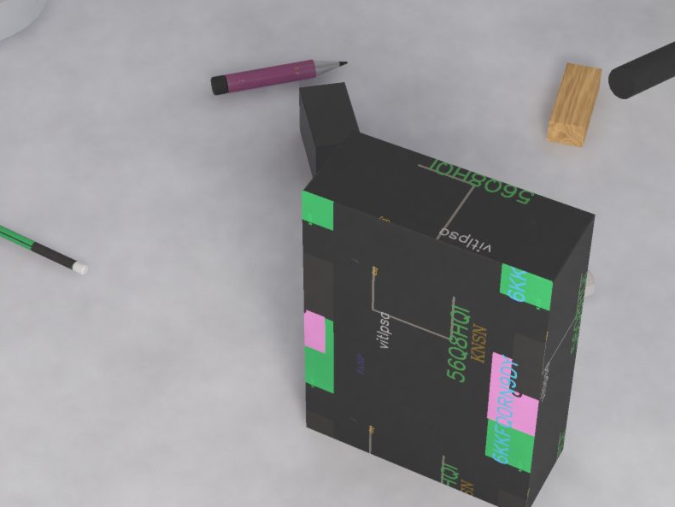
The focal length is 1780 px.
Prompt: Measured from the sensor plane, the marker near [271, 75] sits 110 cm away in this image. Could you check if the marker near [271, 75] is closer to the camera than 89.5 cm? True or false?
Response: false

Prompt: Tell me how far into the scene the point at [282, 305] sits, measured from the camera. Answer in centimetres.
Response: That's 97.5 cm.

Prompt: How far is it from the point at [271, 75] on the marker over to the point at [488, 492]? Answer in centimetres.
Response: I get 33.9 cm.

